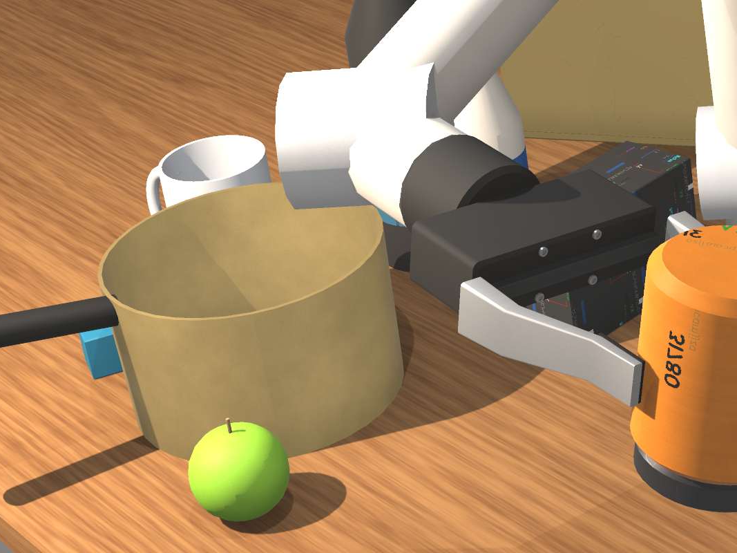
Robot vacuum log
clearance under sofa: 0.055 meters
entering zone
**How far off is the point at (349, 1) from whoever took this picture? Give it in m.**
about 2.251 meters

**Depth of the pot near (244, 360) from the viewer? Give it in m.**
about 1.464 meters

